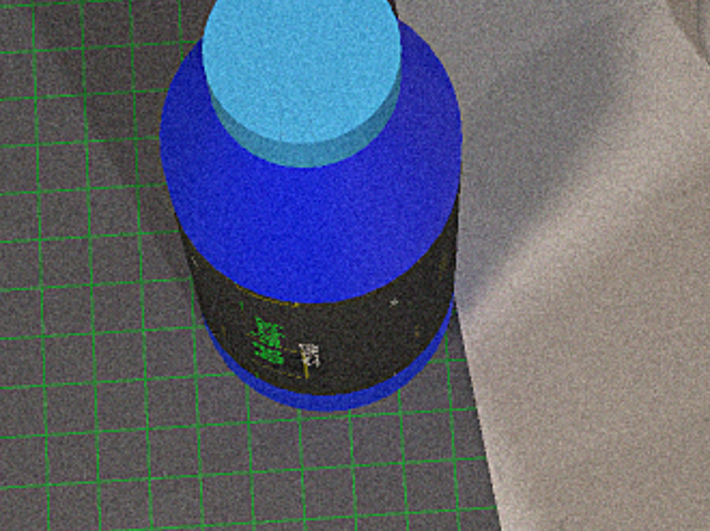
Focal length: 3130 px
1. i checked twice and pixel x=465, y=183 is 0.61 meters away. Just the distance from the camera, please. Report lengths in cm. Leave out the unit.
61
